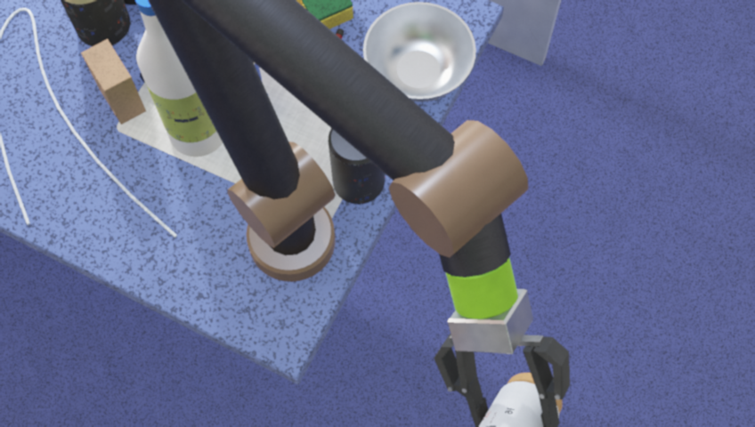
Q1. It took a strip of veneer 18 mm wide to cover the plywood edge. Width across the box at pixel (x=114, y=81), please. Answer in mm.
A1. 39 mm

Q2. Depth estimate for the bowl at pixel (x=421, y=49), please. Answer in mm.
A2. 1384 mm

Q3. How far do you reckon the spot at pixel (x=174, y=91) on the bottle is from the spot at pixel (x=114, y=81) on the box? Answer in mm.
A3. 136 mm

